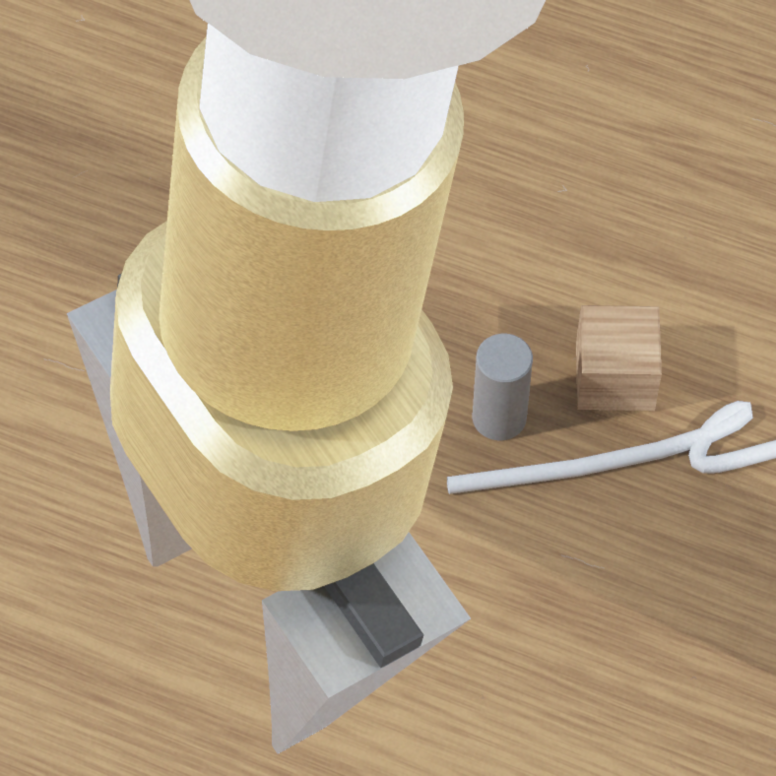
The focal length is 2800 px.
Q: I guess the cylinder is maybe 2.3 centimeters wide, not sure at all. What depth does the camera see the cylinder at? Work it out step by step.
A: Actual size ≈ 2.0 cm
Edge pixels: (475, 385), (529, 388)
Size in the image = √((529 - 475)² + (388 - 385)²) = 54 px
Depth = focal length × actual size / size in the image = 2800 × 2.0 / 54 = 103.7 cm
